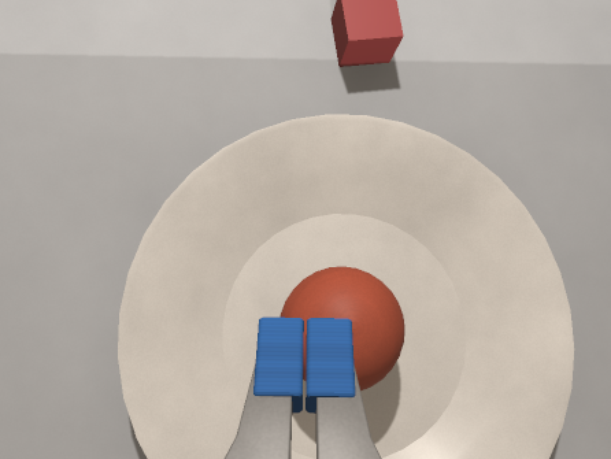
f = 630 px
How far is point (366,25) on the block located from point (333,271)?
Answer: 126 mm.
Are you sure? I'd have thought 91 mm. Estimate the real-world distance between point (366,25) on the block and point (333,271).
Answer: 126 mm.
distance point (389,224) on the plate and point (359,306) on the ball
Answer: 75 mm.
